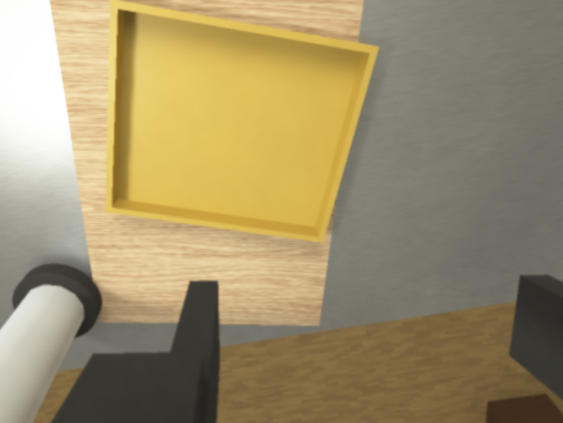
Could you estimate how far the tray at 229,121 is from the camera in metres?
0.356

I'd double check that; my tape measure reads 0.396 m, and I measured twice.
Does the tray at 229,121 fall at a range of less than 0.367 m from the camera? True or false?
False.

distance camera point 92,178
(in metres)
0.41

